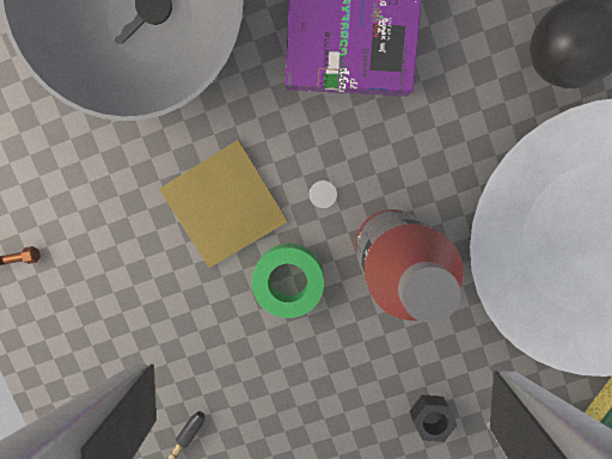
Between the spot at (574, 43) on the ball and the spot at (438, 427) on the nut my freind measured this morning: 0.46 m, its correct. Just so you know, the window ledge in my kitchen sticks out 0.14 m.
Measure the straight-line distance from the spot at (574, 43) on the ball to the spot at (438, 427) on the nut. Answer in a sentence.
You said it's 0.46 m.
